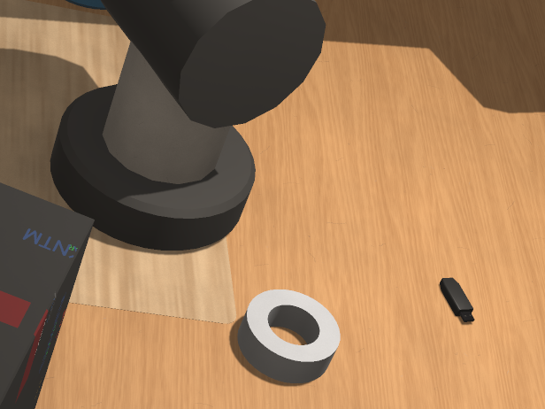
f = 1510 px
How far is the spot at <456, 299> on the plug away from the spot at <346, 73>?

~23.8 centimetres.

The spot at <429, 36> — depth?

~120.7 centimetres.

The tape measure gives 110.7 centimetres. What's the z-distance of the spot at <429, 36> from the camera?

110.7 centimetres.

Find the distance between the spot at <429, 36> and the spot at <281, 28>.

~35.5 centimetres.

